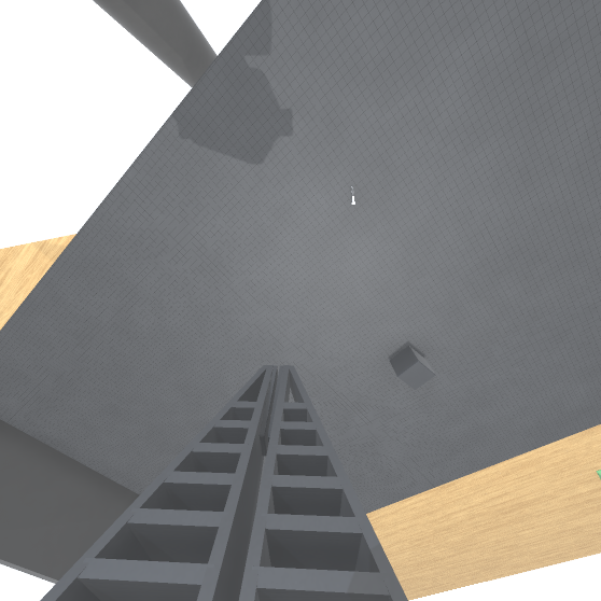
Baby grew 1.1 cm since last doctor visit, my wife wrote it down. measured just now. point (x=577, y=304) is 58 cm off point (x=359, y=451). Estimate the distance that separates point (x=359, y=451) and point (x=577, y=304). 58 cm
